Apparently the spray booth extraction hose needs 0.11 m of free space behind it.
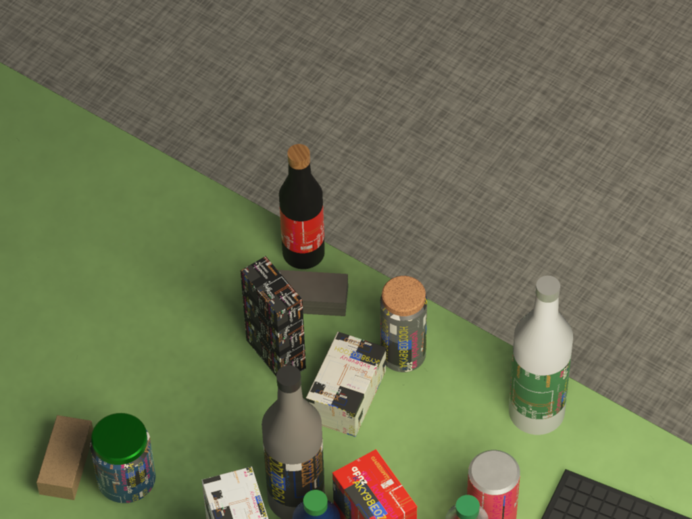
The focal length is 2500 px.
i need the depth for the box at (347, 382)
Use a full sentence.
Along the camera's viewing axis, the box at (347, 382) is 3.34 m out.
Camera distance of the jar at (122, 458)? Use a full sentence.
The distance between the lens and the jar at (122, 458) is 3.22 m.
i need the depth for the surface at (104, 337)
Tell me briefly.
The camera depth at the surface at (104, 337) is 3.46 m.
